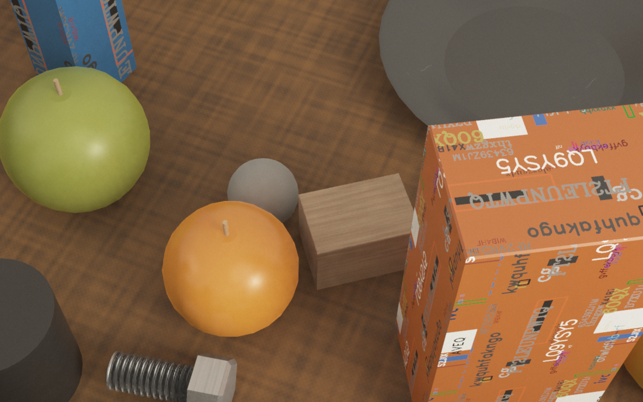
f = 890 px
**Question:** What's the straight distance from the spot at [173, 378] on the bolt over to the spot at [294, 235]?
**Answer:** 4.6 inches

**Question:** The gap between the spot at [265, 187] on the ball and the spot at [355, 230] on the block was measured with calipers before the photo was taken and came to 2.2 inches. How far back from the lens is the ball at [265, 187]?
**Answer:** 19.2 inches

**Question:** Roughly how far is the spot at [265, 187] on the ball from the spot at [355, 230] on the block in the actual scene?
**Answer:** 2.2 inches

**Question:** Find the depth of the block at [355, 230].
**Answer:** 18.6 inches

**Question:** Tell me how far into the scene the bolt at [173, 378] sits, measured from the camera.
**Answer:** 17.2 inches

